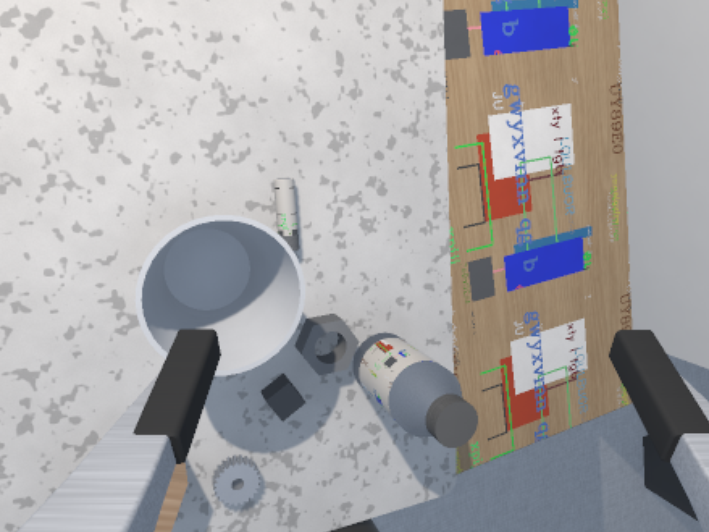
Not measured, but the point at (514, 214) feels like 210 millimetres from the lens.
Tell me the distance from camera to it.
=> 475 millimetres
